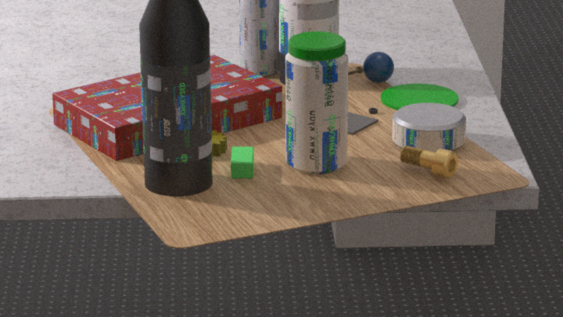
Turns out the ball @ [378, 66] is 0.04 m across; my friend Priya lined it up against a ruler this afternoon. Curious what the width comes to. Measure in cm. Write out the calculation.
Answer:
Real span ≈ 4.0 cm (given)
No estimate is needed, so the answer is 4.0 cm.
